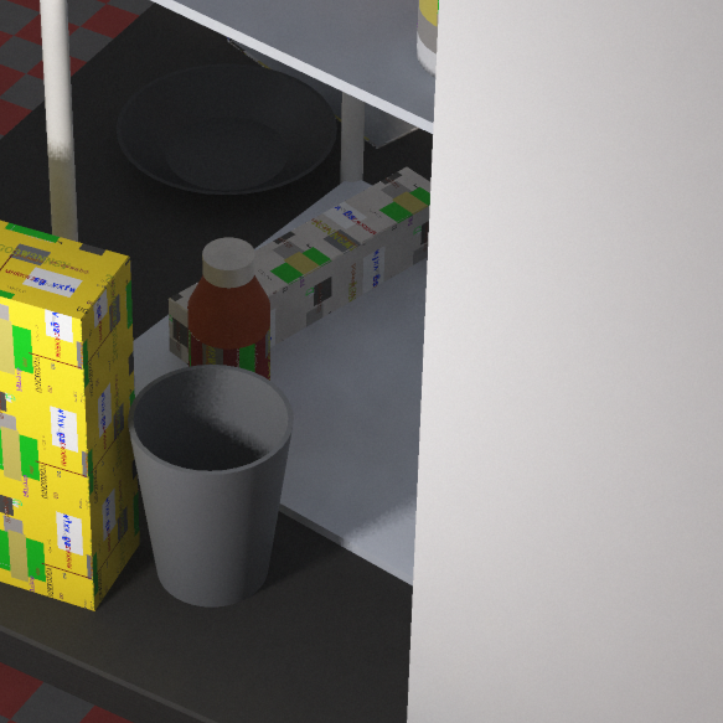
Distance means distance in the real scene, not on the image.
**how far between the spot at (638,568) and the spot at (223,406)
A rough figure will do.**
roughly 0.3 m

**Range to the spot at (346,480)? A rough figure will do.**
It's 1.8 m away.

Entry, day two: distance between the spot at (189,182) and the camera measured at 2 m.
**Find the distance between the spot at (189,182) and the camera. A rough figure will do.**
Depth: 2 m.

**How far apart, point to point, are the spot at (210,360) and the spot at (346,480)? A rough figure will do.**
I get 0.1 m.

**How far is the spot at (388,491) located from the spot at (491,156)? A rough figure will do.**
It comes to 0.4 m.

